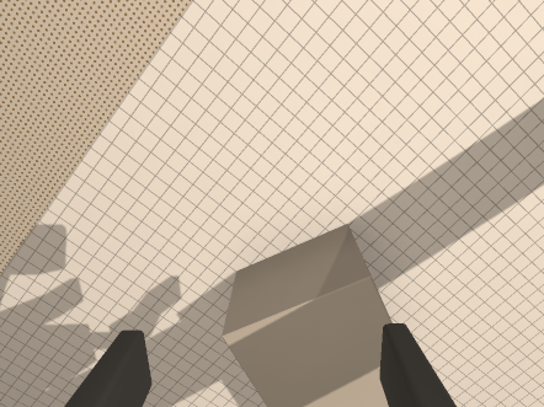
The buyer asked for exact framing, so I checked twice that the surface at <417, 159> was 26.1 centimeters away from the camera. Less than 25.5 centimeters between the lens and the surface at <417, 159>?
No
